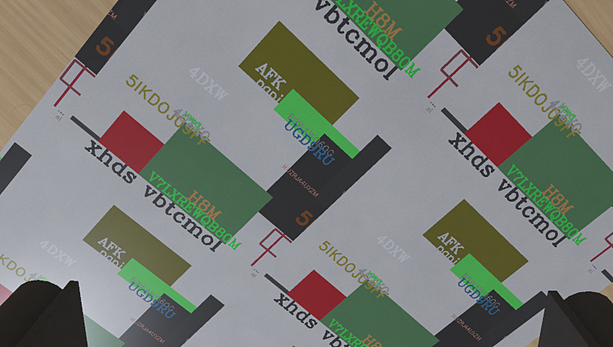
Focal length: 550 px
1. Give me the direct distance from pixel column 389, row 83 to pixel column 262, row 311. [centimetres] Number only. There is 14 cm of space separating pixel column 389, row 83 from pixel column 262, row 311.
14
